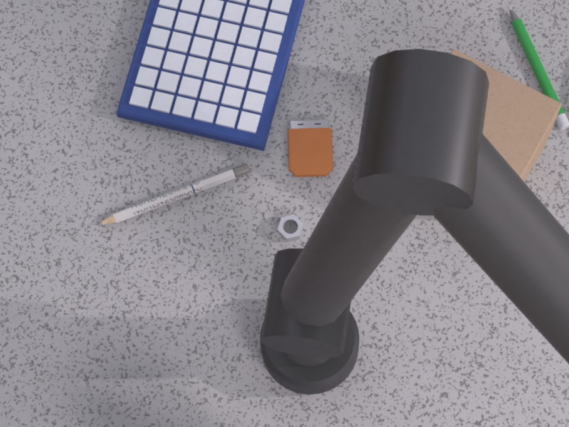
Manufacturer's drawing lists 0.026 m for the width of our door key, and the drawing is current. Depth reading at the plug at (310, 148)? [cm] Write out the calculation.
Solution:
Real span ≈ 3.7 cm
Edge pixels: (288, 149), (332, 147)
Span in pixels = sqrt((332 - 288)^2 + (149 - 147)^2) = 44 px
Focal length ≈ 1570 px
Depth = focal length * real span / span in pixels = 1570 * 3.7 / 44 = 132.0 cm
